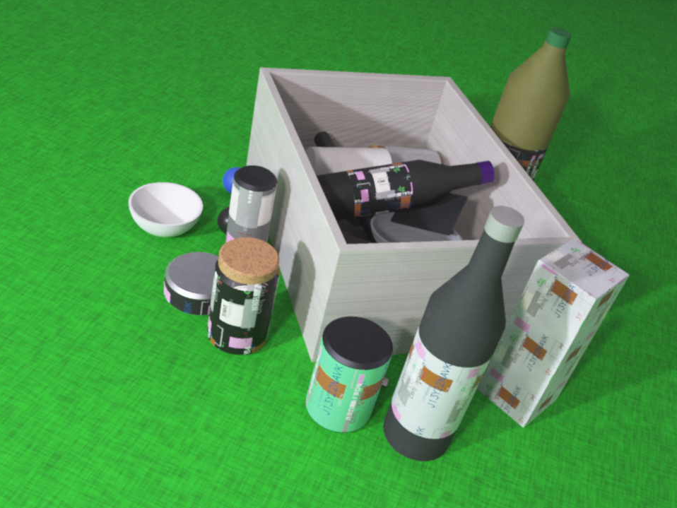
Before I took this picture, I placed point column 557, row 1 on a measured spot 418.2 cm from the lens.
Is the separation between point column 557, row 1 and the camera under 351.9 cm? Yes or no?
No
